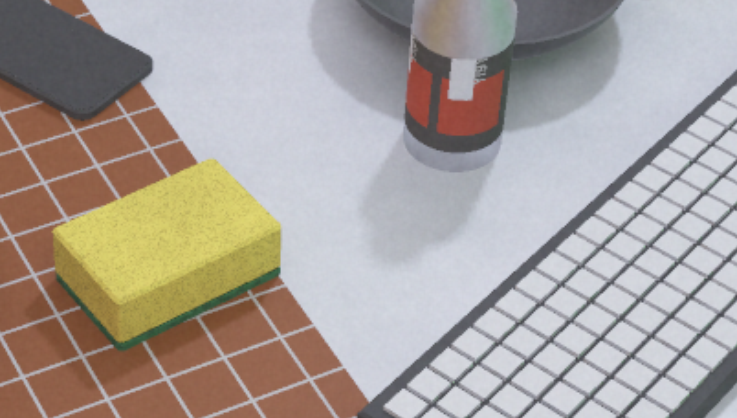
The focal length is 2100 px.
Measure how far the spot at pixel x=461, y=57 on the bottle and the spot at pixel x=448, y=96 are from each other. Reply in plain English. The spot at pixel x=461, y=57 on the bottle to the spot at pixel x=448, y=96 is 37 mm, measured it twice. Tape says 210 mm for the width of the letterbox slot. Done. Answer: It's 37 mm, as stated.
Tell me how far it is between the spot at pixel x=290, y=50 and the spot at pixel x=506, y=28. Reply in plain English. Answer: 231 mm
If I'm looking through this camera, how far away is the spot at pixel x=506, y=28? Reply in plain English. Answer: Depth: 1475 mm.
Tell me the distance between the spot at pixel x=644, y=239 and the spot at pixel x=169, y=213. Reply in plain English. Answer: 331 mm
